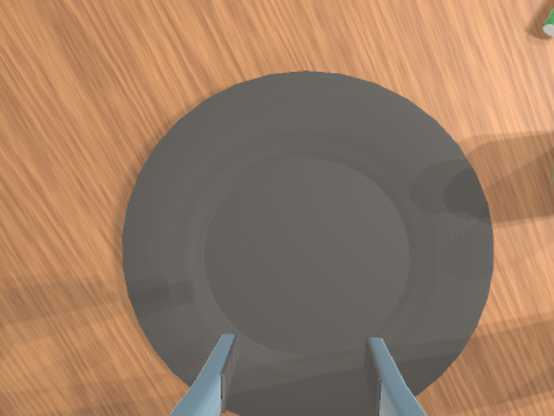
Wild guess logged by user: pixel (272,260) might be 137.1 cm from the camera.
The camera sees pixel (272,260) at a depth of 26.5 cm.
